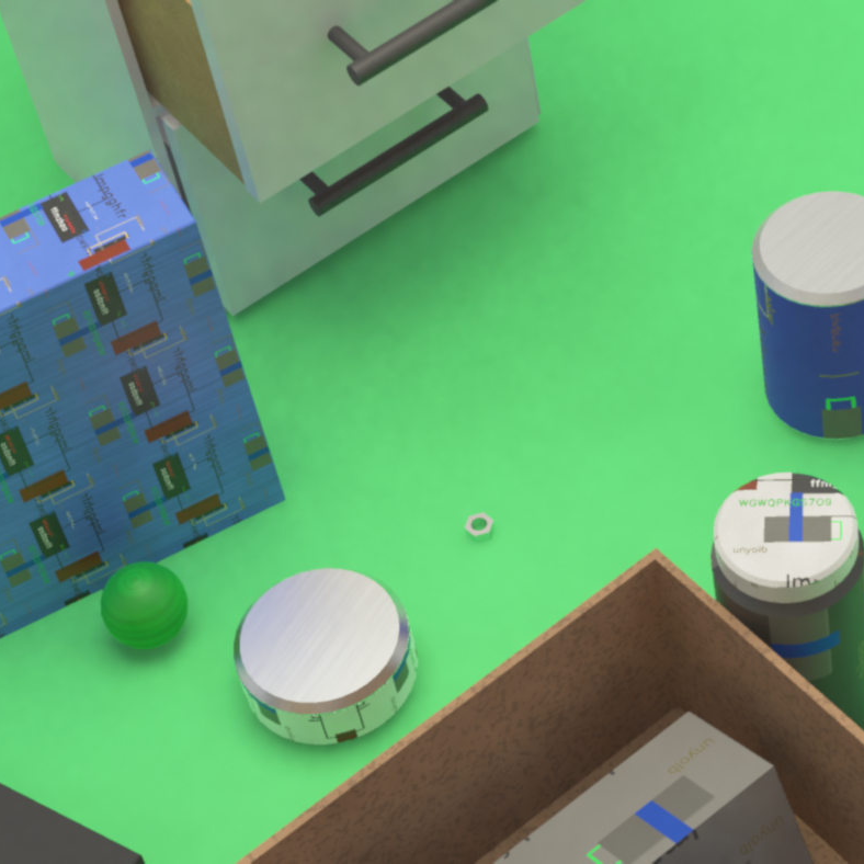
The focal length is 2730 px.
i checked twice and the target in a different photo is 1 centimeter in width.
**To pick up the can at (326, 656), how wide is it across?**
roughly 8.3 centimeters

